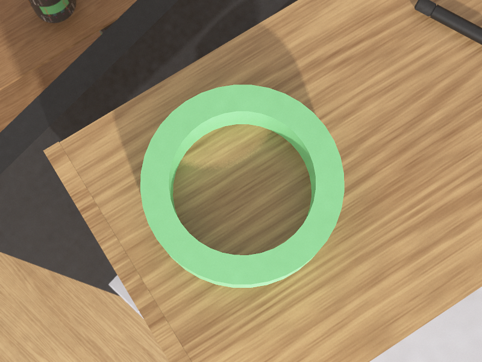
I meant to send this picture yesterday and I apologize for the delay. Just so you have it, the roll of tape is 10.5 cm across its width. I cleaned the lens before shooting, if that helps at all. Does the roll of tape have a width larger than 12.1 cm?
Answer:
No
